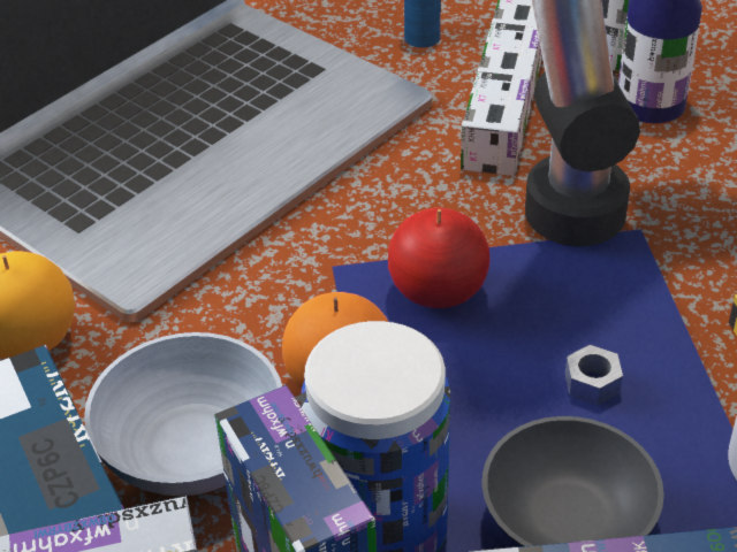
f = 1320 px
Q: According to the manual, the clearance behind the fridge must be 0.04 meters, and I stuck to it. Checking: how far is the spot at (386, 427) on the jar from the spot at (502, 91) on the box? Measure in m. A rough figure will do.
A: 0.43 meters or so.
